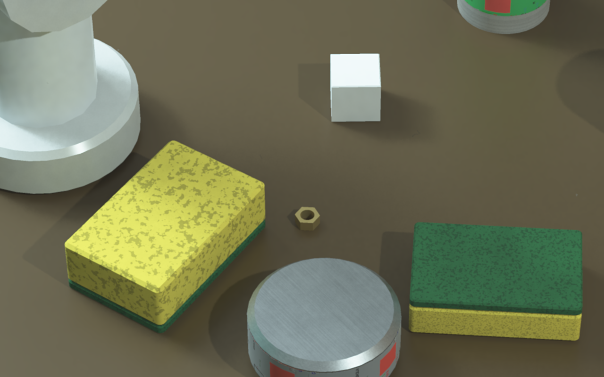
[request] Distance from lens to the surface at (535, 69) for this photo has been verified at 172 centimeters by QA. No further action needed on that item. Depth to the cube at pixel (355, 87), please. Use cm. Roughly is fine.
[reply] 166 centimeters.
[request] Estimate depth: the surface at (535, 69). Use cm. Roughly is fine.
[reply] 172 centimeters.
